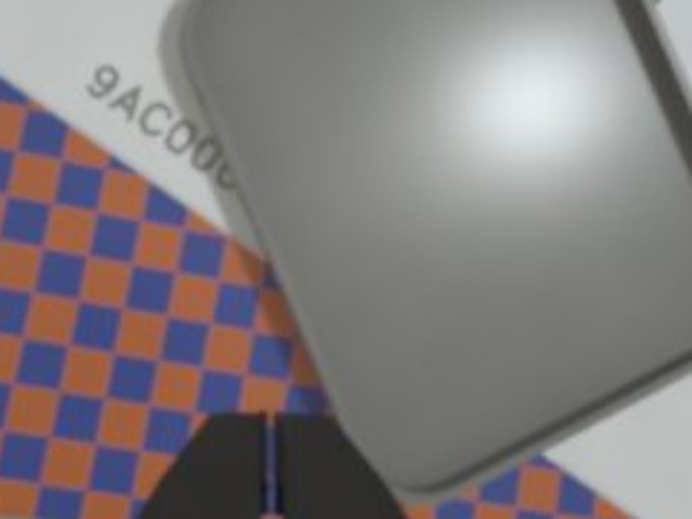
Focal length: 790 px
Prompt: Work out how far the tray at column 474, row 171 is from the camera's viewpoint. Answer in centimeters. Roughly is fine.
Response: 34

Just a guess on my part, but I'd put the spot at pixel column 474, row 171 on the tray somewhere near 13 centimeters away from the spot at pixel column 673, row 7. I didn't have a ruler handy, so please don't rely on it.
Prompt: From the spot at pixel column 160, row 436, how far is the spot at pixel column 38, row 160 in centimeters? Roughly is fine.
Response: 12

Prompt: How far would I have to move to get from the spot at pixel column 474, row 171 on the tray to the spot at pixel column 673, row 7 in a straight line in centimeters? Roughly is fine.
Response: 12

